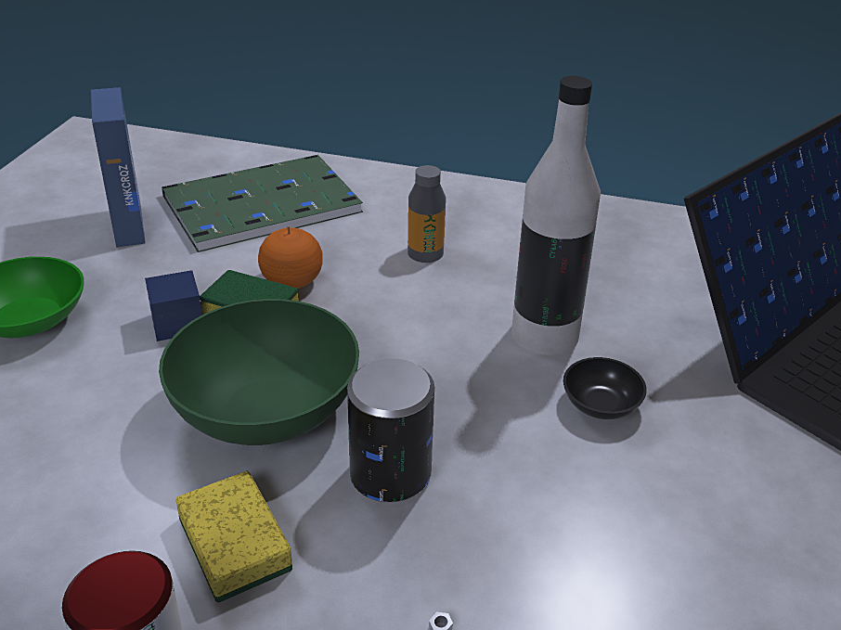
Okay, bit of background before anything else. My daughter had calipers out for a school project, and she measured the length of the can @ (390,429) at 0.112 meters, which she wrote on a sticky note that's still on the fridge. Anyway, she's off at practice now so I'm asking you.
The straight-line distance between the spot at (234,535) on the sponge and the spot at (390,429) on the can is 0.133 meters.
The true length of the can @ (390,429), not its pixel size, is 0.112 meters.
